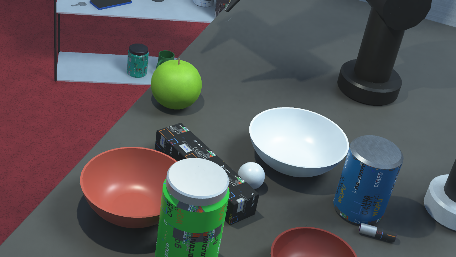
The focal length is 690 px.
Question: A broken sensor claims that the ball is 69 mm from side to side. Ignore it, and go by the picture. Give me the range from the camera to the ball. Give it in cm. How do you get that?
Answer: Real span: about 3.7 cm
Opposite edges: (243, 165), (262, 182)
Span in pixels = sqrt((262 - 243)^2 + (182 - 165)^2) = 25 px
Depth = focal length * real span / span in pixels = 690 * 3.7 / 25 = 102.1 cm
